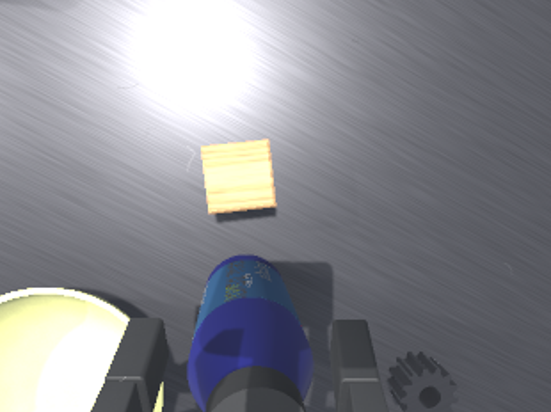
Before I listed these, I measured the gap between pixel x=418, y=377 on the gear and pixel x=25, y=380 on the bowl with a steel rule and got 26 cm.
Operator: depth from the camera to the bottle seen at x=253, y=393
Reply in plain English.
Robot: The z-distance from the camera to the bottle seen at x=253, y=393 is 14.6 cm.
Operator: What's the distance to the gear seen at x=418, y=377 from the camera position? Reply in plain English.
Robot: The distance between the lens and the gear seen at x=418, y=377 is 29.9 cm.
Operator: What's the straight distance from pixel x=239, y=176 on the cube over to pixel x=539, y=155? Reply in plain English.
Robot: The Euclidean distance from pixel x=239, y=176 on the cube to pixel x=539, y=155 measures 21.9 cm.
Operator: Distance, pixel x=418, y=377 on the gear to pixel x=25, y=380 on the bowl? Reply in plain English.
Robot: The vector from pixel x=418, y=377 on the gear to pixel x=25, y=380 on the bowl has a length of 26 cm.
